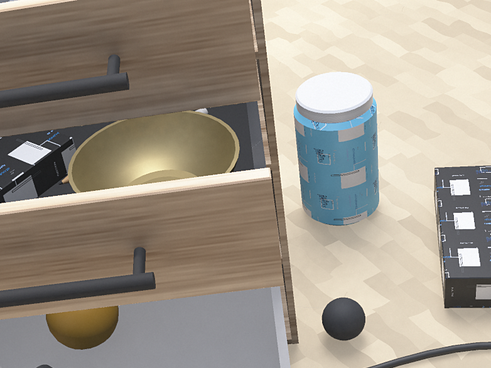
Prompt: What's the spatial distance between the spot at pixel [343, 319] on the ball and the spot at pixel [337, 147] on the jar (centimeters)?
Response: About 18.3cm

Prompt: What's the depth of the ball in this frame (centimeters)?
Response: About 83.7cm

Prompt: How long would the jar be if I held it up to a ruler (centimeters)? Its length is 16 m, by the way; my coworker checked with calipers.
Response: About 15.9cm, going by the photo. Is 16 m a typo?

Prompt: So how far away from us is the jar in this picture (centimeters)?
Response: About 91.8cm

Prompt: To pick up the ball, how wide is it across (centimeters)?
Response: About 3.8cm

